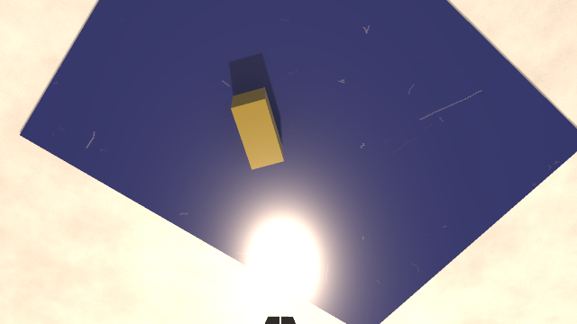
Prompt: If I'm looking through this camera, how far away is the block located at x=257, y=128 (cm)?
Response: 29.5cm.

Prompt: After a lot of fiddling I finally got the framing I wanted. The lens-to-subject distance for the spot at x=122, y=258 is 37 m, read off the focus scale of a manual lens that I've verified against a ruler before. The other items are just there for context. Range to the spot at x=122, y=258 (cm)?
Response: It looks closer to 37cm, so I'd double-check that 37 m.

